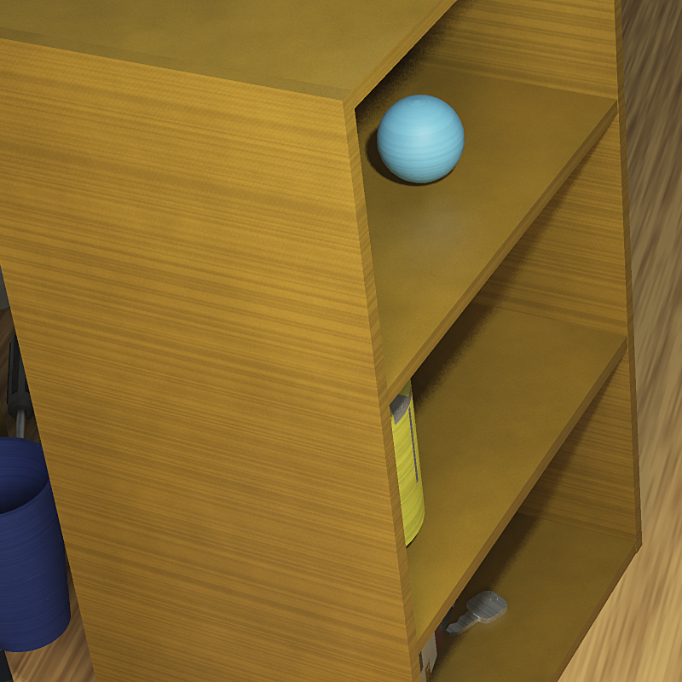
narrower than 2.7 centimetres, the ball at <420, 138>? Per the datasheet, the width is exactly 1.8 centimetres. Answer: yes
